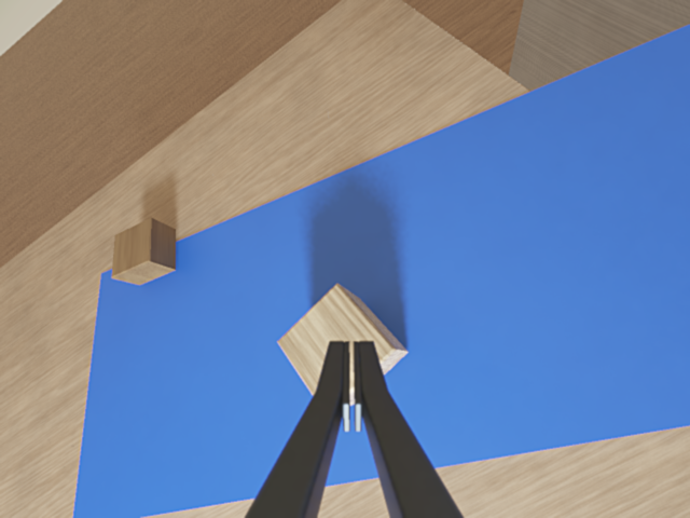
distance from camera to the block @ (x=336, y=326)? 0.178 m
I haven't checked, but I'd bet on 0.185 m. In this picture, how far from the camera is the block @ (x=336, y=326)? 0.178 m
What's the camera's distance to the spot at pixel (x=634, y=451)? 0.16 m
